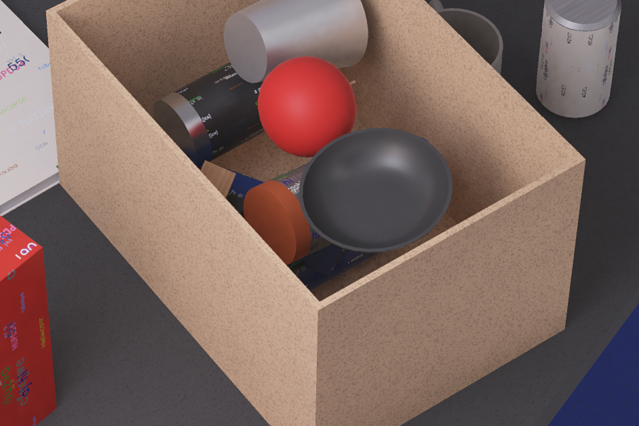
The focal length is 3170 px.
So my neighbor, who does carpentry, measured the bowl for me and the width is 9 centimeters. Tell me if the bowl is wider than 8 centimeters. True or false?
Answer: True
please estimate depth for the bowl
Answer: Around 189 centimeters
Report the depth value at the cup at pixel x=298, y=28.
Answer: Around 194 centimeters
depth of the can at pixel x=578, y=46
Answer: Around 202 centimeters
